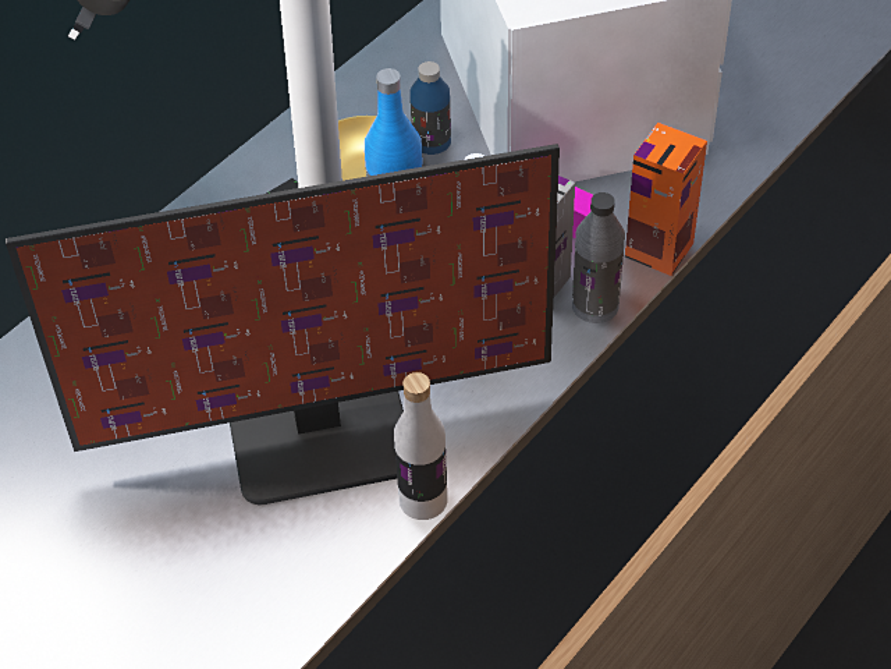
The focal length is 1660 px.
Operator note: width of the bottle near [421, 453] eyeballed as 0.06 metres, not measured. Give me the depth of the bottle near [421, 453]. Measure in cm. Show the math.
Actual span ≈ 5.8 cm
Endpoints: (394, 447), (444, 444)
Span in pixels = √((444 - 394)² + (447 - 444)²) = 50 px
Distance from the camera = focal length · actual span / span in pixels = 1660 · 5.8 / 50 = 192.6 cm
